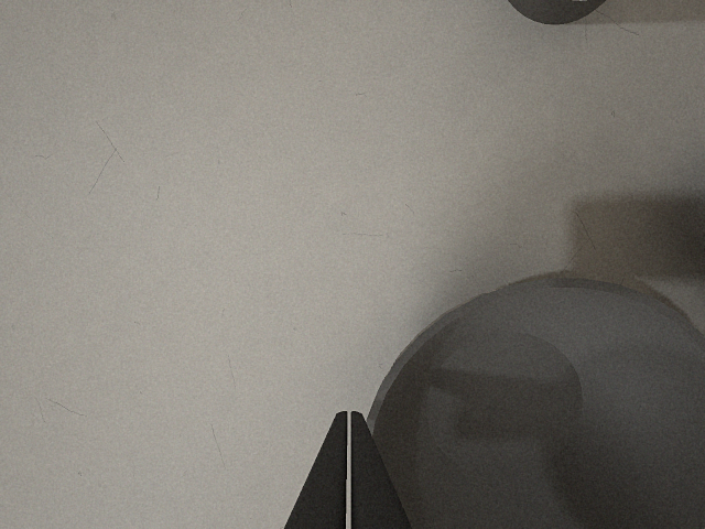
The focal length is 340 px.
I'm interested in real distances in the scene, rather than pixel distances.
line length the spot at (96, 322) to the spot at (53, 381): 3.6 cm
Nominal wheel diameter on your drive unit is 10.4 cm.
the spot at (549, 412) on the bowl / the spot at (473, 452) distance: 3.8 cm
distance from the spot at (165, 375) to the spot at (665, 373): 20.3 cm
